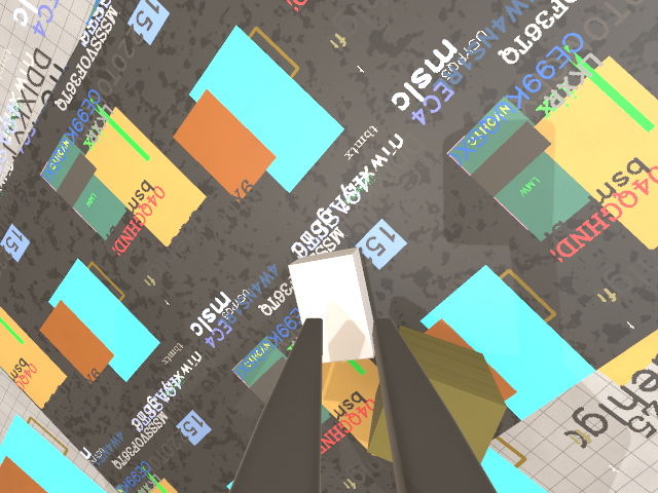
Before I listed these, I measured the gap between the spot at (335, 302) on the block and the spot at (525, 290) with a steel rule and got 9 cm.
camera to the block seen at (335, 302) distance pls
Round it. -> 16 cm
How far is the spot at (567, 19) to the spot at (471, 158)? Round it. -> 6 cm
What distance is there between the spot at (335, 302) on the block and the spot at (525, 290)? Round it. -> 9 cm
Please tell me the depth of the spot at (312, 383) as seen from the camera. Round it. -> 11 cm
